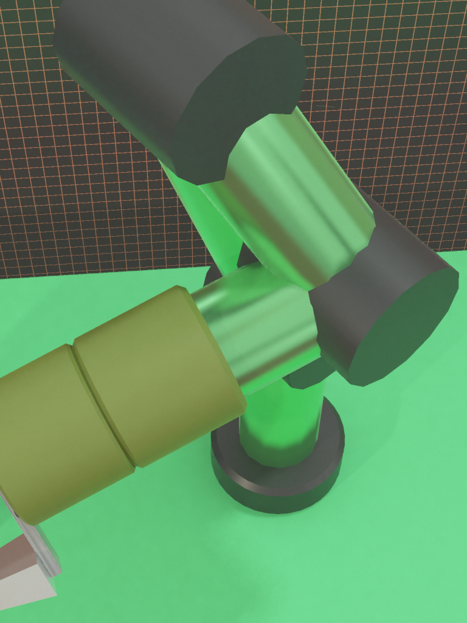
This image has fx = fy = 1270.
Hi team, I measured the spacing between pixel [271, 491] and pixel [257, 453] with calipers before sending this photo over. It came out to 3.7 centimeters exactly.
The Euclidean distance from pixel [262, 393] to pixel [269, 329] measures 30.6 centimeters.
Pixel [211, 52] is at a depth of 64.1 centimeters.
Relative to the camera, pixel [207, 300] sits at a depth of 78.2 centimeters.
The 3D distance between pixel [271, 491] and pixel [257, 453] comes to 3.7 centimeters.
